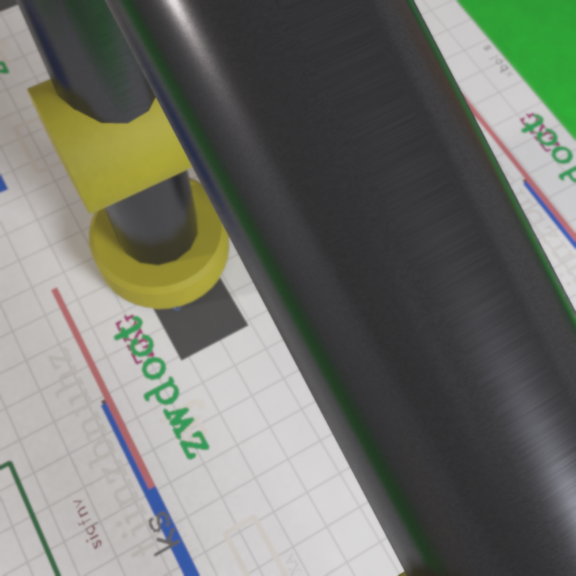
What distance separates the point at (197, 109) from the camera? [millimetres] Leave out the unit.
155
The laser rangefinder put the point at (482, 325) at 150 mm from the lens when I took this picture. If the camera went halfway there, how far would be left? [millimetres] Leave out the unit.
75
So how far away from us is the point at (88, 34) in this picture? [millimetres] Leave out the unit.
382
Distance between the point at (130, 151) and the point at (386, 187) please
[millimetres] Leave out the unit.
312
